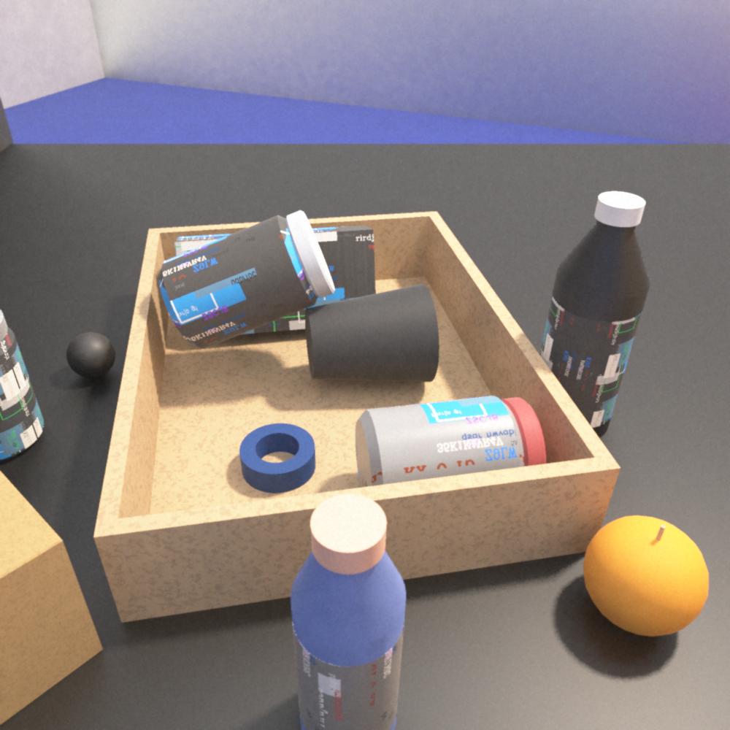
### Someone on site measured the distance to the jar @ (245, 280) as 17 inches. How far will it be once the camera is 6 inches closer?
11 inches.

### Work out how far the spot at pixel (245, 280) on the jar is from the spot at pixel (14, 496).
7.7 inches.

